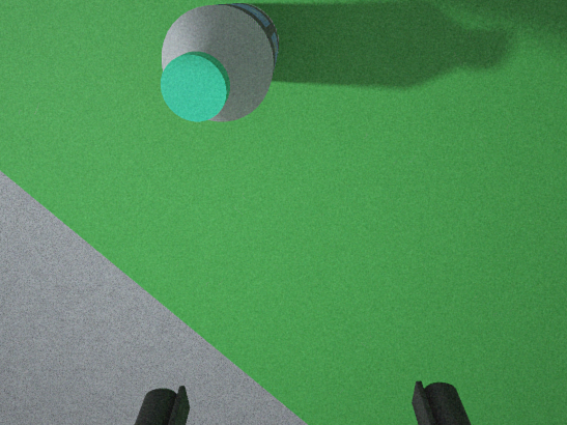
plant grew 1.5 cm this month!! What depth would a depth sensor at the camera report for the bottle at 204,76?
The bottle at 204,76 sits about 17.6 cm away.
